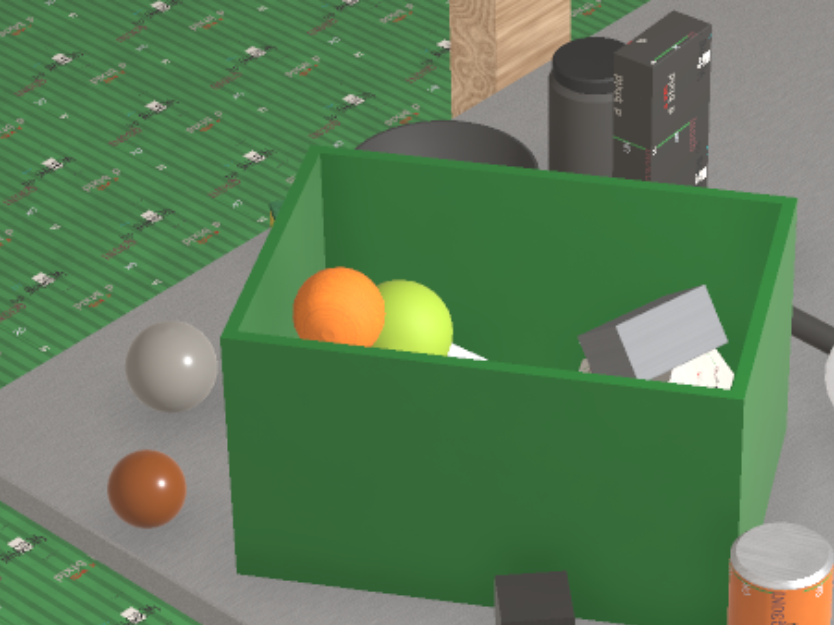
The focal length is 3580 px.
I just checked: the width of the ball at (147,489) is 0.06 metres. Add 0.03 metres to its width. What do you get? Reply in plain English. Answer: That comes to 0.09 metres.
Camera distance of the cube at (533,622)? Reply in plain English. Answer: The camera is 2.64 metres from the cube at (533,622).
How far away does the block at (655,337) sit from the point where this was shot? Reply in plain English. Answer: Depth: 2.71 metres.
